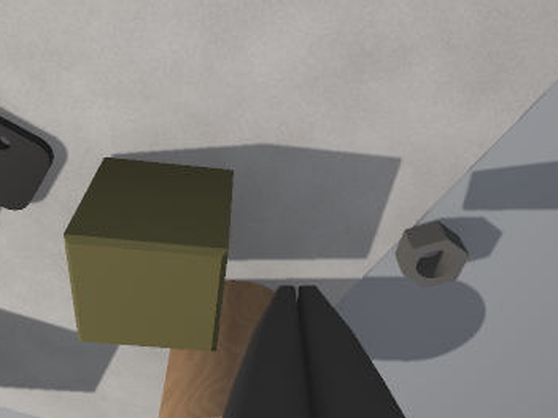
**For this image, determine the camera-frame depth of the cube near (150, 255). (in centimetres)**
9.2 cm

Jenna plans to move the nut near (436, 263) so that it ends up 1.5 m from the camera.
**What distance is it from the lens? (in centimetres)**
13.8 cm

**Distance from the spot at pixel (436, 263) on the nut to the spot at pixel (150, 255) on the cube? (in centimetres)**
8.6 cm

